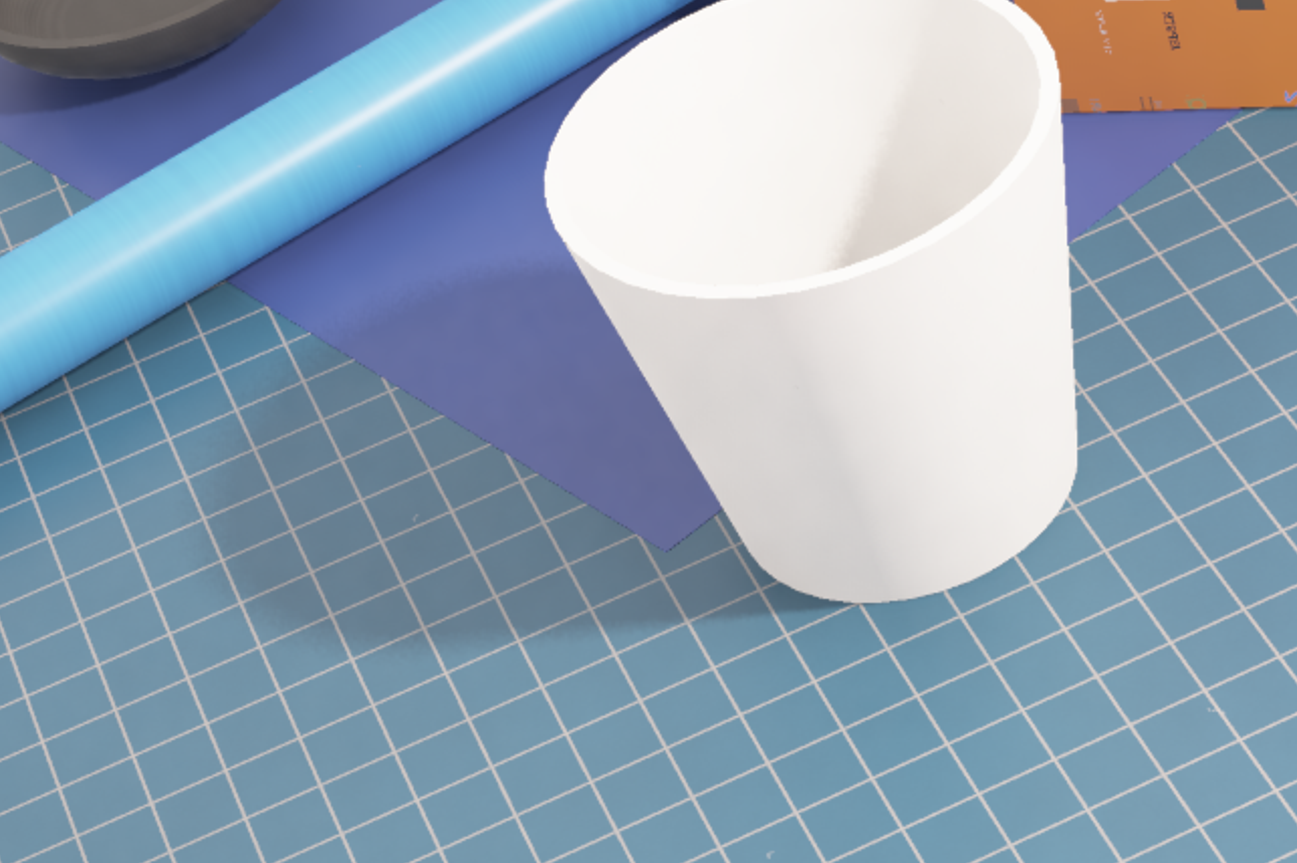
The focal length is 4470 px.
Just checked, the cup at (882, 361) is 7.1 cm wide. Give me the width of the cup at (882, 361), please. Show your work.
True span = 7.1 cm, as given
Answer: 7.1 cm
